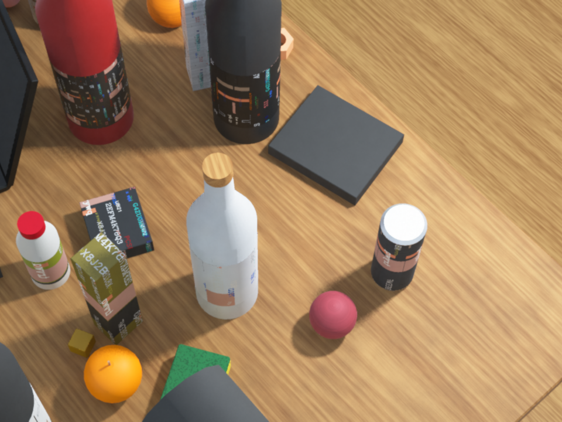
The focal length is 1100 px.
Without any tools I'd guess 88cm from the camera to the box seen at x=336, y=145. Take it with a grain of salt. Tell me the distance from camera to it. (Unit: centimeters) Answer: 141.6
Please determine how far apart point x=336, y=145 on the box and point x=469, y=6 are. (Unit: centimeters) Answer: 128.7
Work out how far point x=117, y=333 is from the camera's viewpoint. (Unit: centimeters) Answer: 128.3
